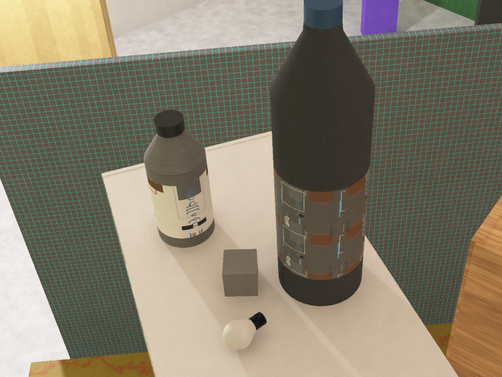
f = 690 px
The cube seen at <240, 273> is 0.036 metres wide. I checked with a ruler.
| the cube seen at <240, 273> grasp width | 0.036 metres. |
